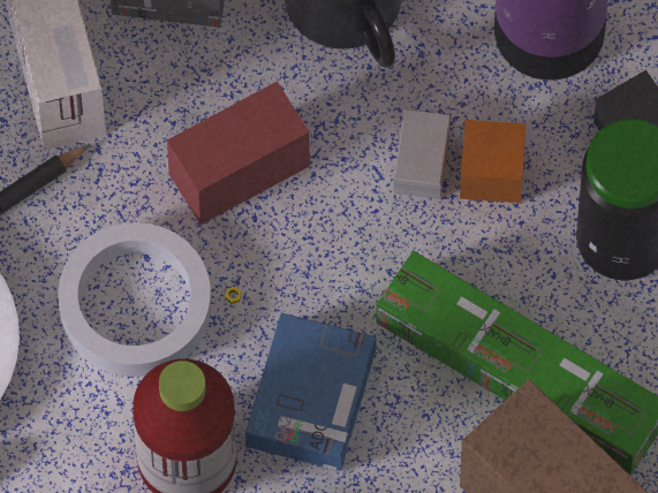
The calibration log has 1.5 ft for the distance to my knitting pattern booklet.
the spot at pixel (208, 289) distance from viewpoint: 14 ft
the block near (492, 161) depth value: 14 ft
